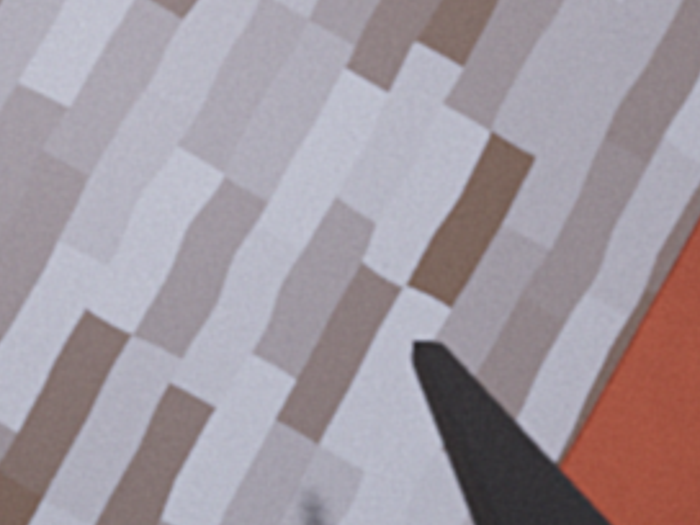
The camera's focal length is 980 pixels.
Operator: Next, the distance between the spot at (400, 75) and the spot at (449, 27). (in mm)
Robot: 19
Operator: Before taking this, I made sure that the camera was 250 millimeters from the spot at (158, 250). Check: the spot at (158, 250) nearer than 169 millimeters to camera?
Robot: no
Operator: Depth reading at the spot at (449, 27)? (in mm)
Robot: 272
